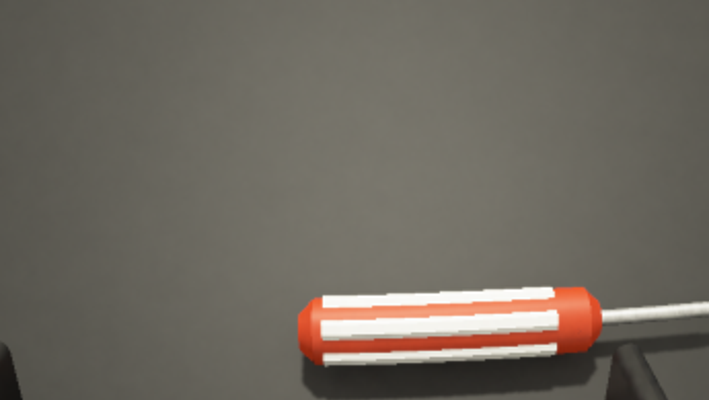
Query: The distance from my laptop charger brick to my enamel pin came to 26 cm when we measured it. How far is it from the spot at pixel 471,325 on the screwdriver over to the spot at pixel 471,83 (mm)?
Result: 76
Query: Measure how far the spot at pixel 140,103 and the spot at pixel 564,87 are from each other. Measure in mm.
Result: 112
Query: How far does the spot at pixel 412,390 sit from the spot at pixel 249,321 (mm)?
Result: 38
